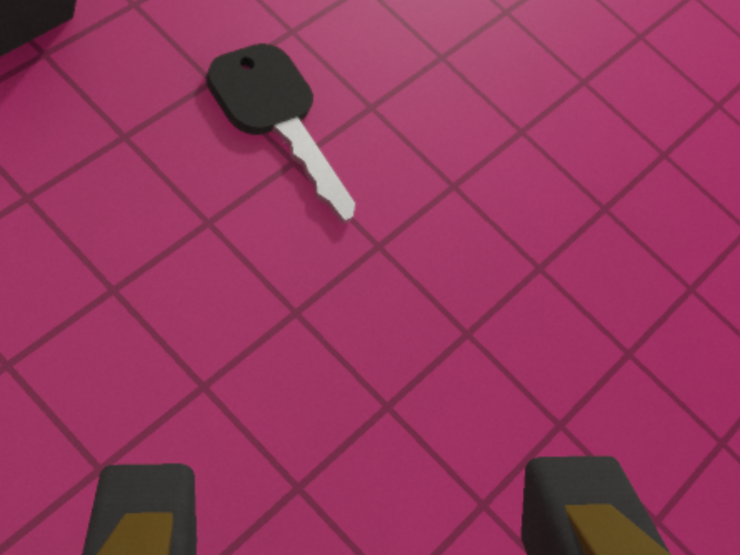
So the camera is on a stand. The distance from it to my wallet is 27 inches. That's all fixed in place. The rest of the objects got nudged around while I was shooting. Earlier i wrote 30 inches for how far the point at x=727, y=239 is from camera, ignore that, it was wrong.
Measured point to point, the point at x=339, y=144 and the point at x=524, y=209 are 2 inches apart.
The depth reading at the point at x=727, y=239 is 13 inches.
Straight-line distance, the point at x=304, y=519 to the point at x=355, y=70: 5 inches.
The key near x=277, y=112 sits 12 inches from the camera.
